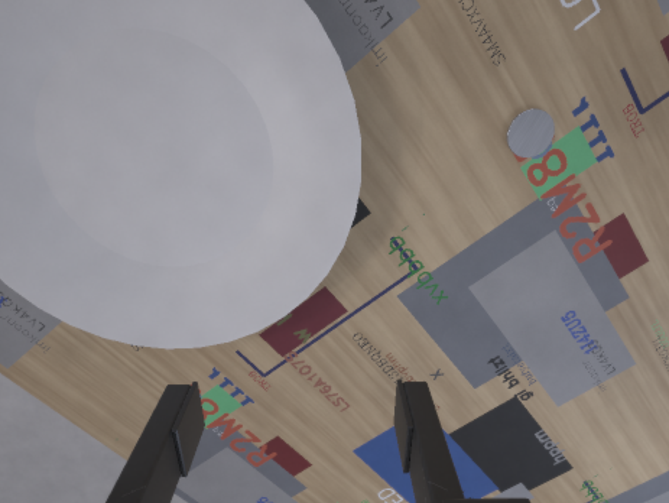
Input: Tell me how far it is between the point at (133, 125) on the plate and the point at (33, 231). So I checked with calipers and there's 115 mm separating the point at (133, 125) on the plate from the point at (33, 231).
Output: 115 mm
